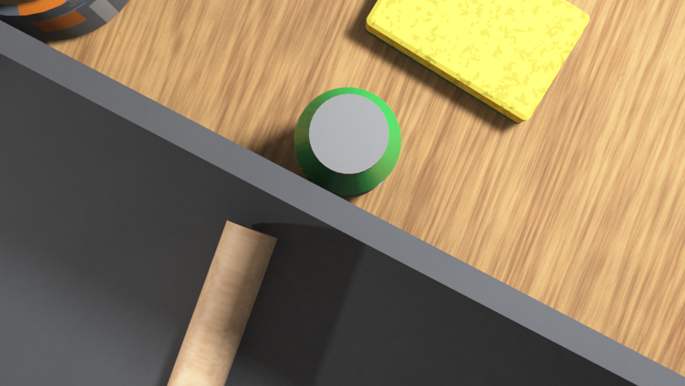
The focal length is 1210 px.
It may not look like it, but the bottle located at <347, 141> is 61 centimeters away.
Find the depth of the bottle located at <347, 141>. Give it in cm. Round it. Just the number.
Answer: 61
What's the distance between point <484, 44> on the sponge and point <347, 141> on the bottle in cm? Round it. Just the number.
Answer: 18
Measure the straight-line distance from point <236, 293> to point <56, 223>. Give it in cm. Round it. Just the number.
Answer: 13
